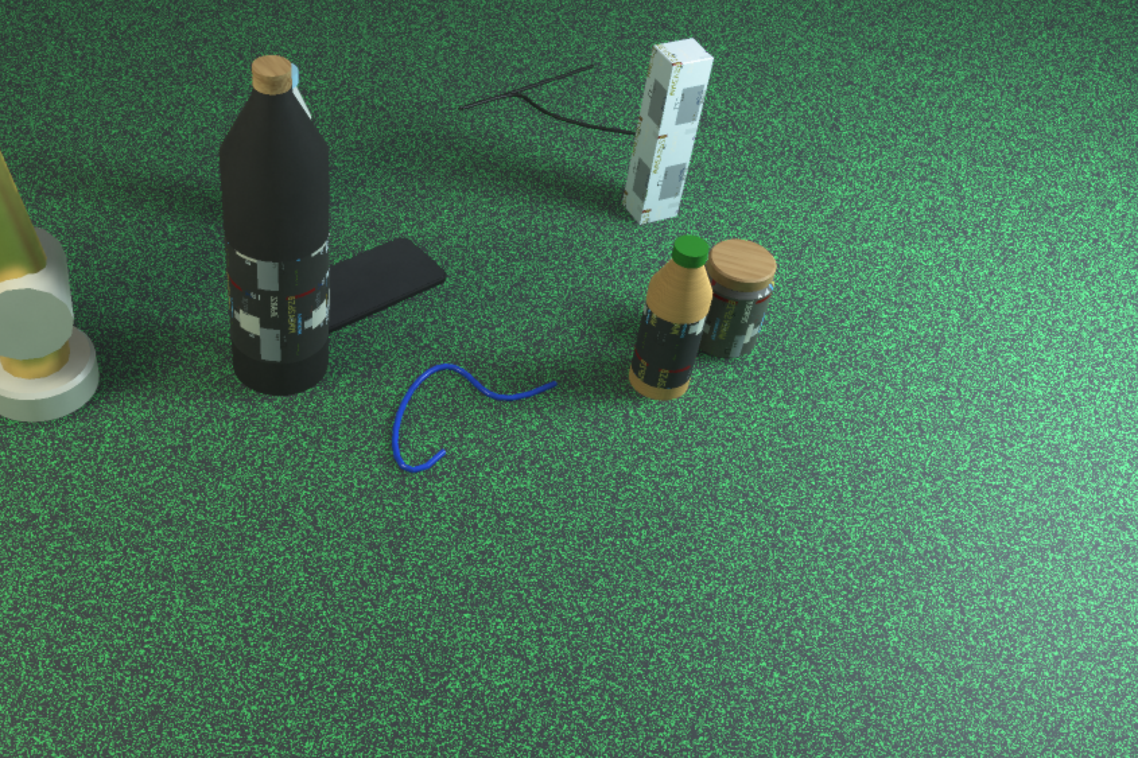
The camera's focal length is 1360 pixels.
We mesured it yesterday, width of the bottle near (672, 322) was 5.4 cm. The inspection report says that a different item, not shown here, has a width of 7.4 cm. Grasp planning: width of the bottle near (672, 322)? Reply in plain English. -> 5.4 cm
